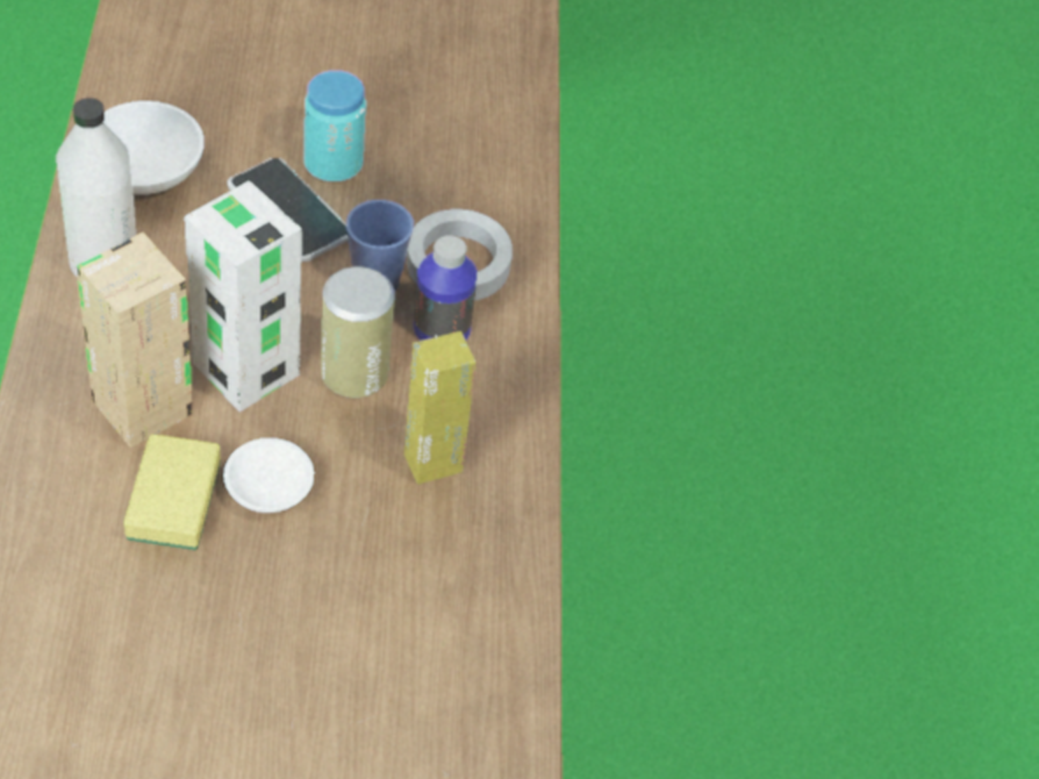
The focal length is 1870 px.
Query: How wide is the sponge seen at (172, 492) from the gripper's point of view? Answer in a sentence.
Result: That'd be about 0.07 m.
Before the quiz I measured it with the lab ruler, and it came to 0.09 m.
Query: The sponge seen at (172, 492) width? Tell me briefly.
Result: 0.09 m
